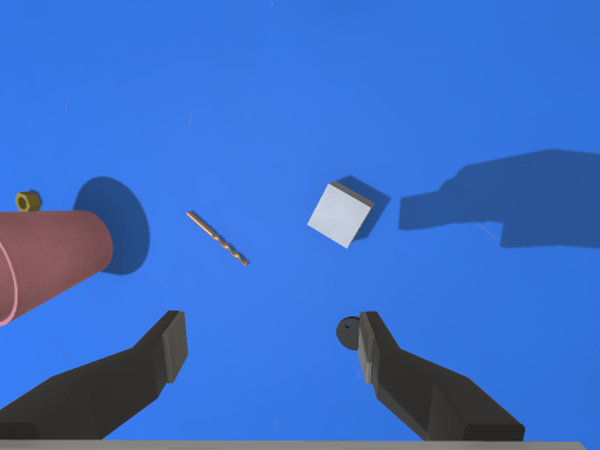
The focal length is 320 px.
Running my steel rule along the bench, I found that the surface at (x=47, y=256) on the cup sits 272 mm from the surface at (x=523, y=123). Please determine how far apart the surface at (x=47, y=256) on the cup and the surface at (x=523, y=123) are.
272 mm
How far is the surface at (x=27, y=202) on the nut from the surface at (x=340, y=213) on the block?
263 mm
